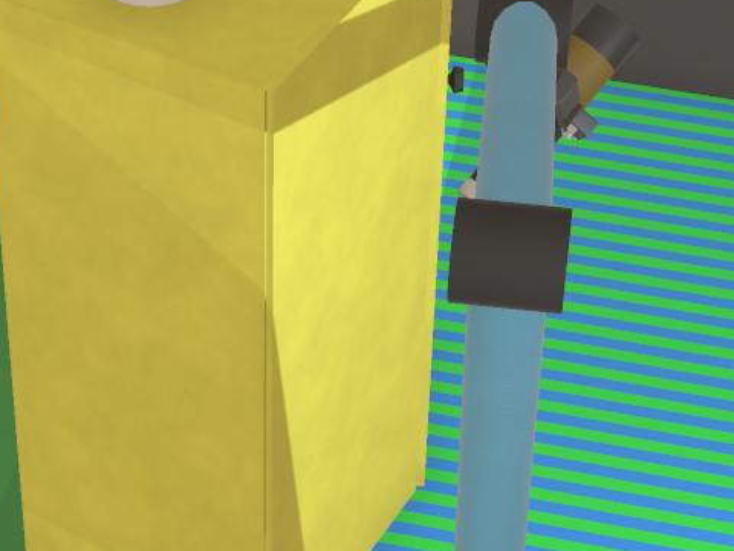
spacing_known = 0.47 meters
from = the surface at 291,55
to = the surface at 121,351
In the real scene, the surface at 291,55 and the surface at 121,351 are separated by 0.47 meters, point to point.
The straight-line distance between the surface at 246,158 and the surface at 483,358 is 0.36 meters.
